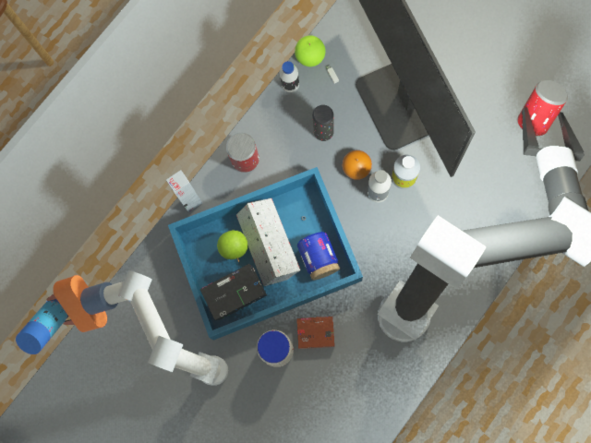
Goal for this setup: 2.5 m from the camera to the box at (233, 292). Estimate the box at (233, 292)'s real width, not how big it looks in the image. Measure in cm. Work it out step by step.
Distance ≈ 197.4 cm
Endpoints: (224, 276), (241, 308)
Size in pixels = sqrt((241 - 224)^2 + (308 - 276)^2) = 36 px
Focal length ≈ 830 px
Real size = distance * size in pixels / focal length = 197.4 * 36 / 830 = 8.6 cm
